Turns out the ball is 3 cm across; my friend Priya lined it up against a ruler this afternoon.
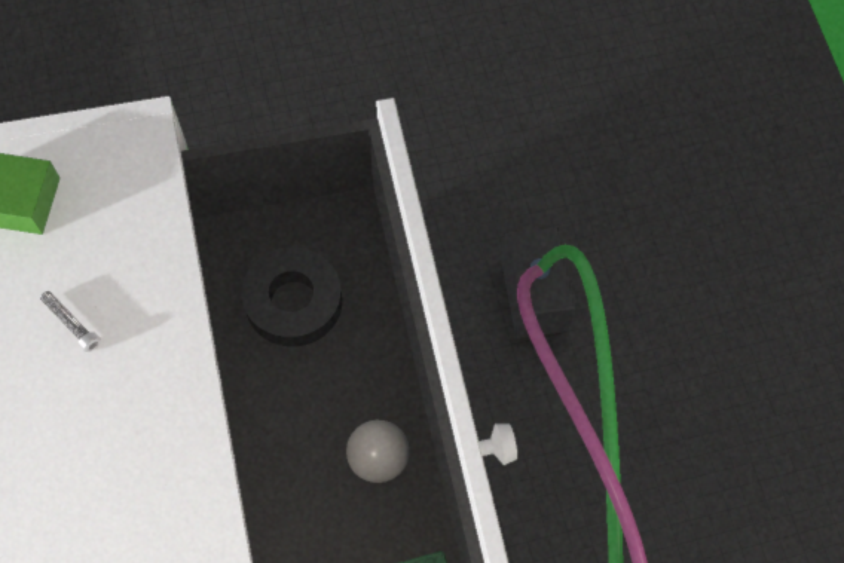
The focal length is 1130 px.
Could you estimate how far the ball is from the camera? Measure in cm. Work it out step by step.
True size = 3.0 cm, as given
Edge pixels: (346, 451), (409, 451)
Size in the image = 409 − 346 = 63 px
Depth = focal length × true size ÷ size in the image = 1130 × 3.0 ÷ 63 = 53.8 cm
